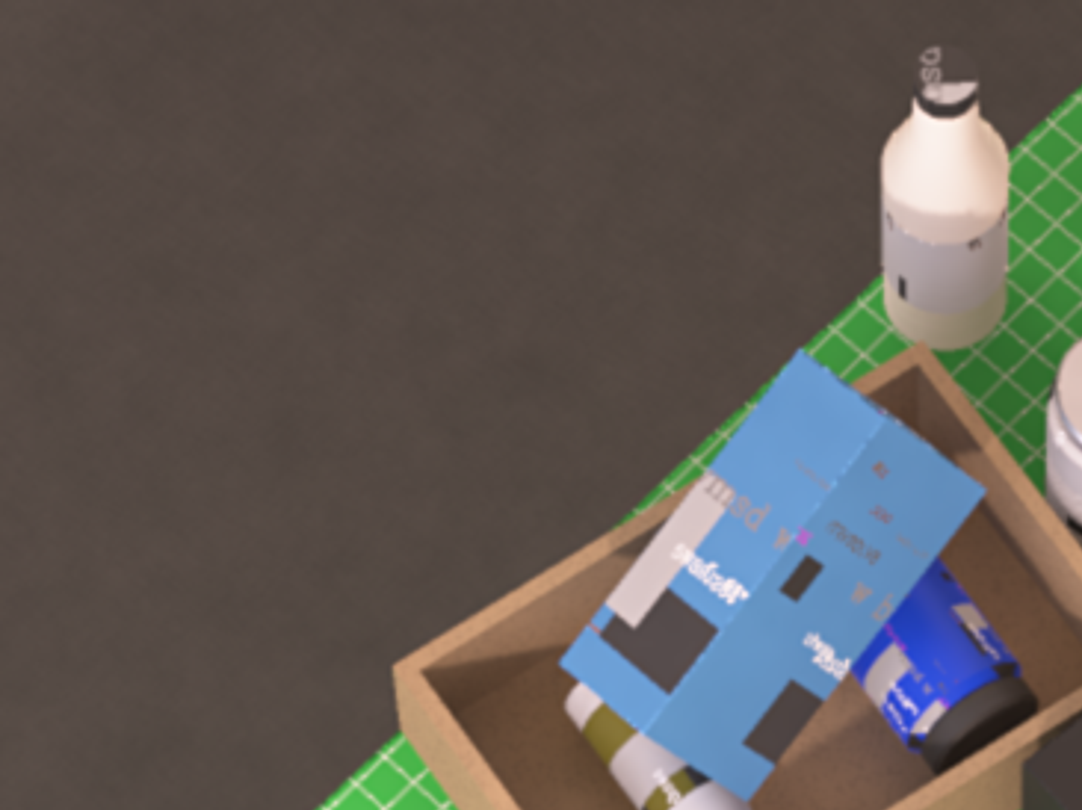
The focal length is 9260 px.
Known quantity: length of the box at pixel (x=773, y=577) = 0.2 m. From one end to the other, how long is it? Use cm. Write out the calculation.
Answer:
Physical span: about 20.0 cm (from the question)
No estimate is needed, so the answer is 20.0 cm.
